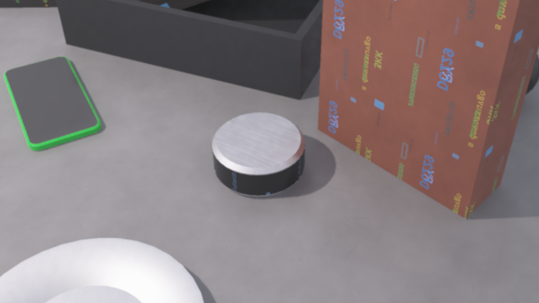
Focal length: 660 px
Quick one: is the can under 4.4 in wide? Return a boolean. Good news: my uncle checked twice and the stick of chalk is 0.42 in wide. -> true
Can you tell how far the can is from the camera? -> 22.9 in
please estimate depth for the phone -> 26.9 in
